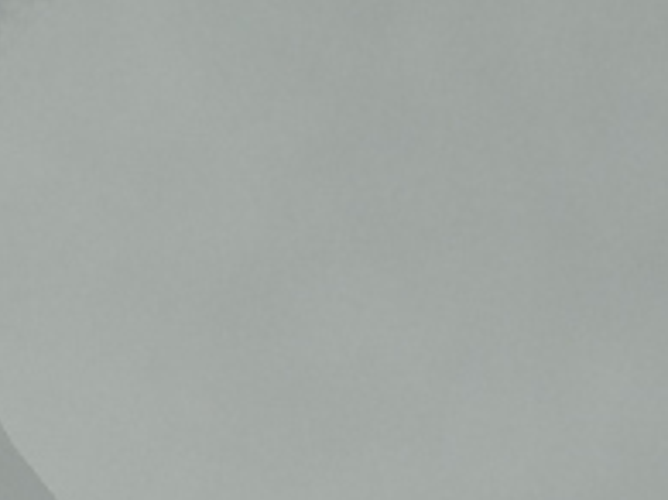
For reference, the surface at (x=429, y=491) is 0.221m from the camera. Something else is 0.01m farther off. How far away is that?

That would be 0.231m.

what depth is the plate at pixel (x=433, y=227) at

That's 0.208m.

